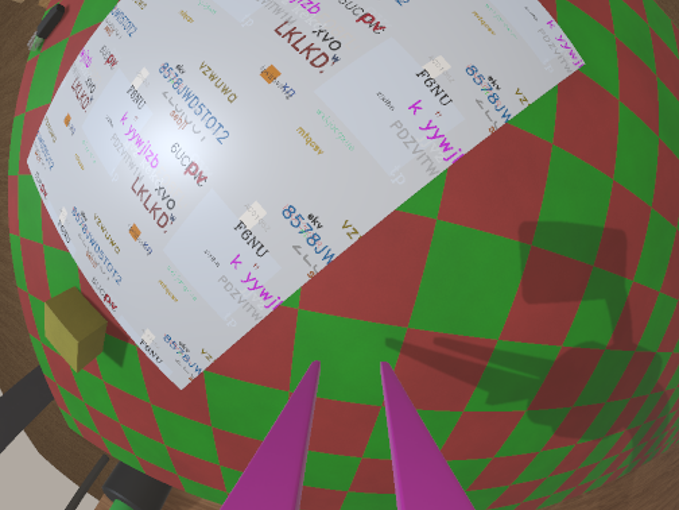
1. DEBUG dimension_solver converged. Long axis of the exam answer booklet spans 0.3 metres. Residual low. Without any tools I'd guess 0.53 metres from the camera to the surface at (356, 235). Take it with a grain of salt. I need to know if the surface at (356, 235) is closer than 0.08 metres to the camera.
No
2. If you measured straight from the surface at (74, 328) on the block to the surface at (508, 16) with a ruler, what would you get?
Somewhere around 0.28 metres.
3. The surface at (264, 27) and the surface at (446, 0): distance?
Looks like 0.08 metres.
